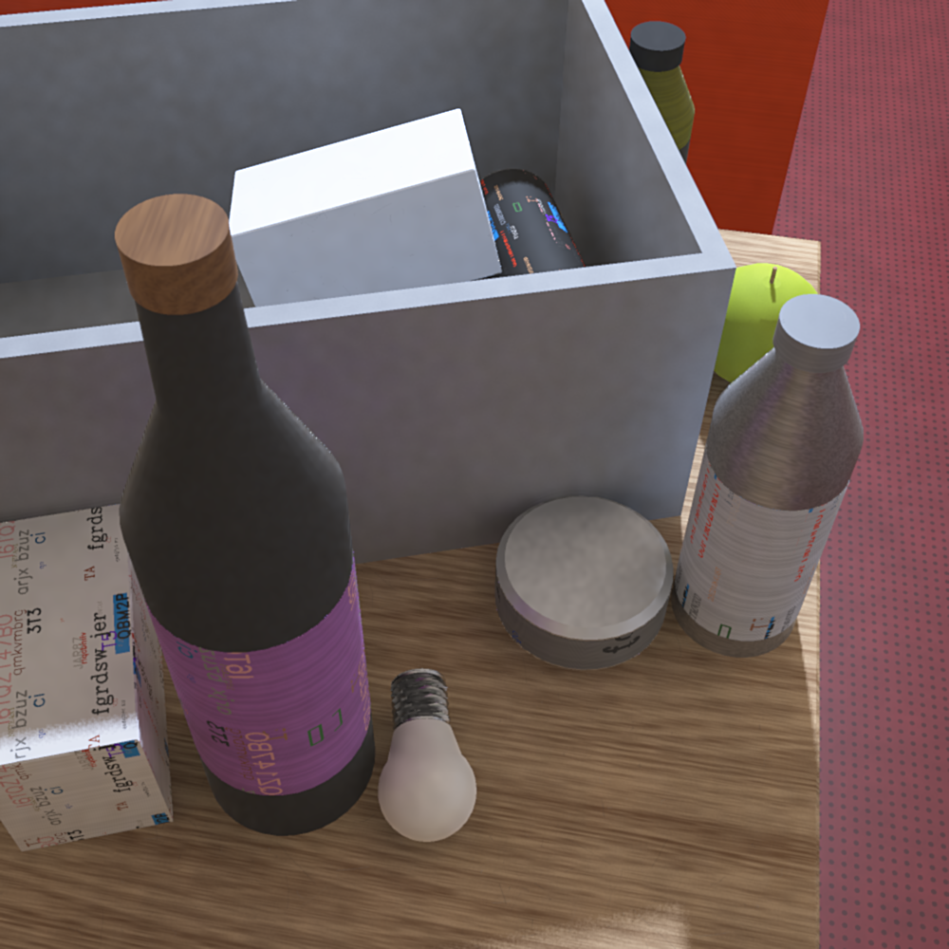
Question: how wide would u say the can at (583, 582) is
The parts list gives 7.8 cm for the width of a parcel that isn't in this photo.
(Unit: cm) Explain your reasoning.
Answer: Distance from the camera ≈ 58.0 cm
Opposite edges: (496, 579), (671, 586)
Size in pixels = √((671 - 496)² + (586 - 579)²) = 175 px
Focal length ≈ 1230 px
Actual size = distance from the camera · size in pixels / focal length = 58.0 · 175 / 1230 = 8.3 cm
